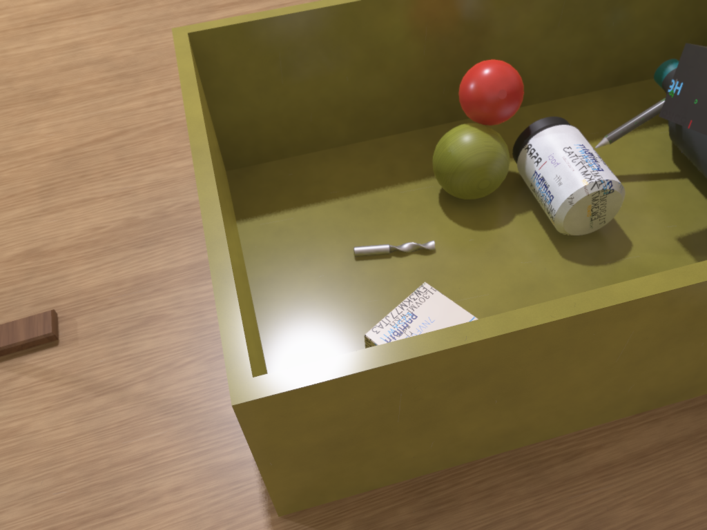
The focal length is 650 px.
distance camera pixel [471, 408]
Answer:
I'd estimate 419 mm.
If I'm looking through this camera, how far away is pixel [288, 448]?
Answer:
It's roughly 394 mm from the lens.
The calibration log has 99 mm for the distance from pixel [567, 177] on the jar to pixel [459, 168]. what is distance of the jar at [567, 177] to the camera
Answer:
588 mm from the camera.
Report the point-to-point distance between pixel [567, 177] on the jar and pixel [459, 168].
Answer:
No need to estimate: it's 99 mm.
